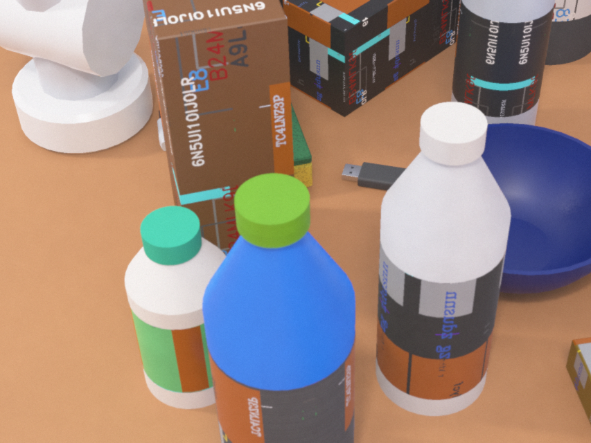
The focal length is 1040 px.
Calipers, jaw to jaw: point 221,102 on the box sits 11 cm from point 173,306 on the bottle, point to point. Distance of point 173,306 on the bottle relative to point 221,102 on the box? 11 cm
